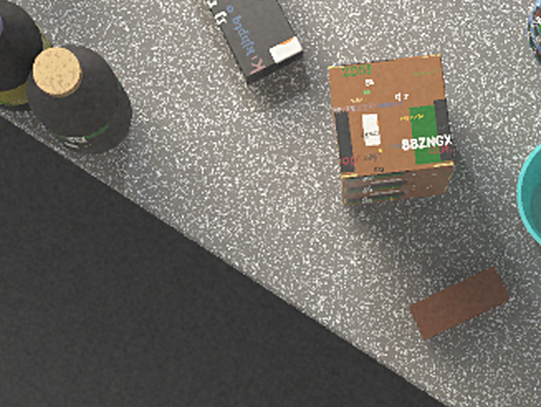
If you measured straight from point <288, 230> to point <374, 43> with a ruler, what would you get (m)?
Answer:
Around 0.15 meters.
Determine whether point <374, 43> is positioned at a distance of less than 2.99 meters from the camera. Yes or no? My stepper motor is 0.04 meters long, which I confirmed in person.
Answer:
yes
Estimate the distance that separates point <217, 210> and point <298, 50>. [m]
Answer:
It comes to 0.13 meters.
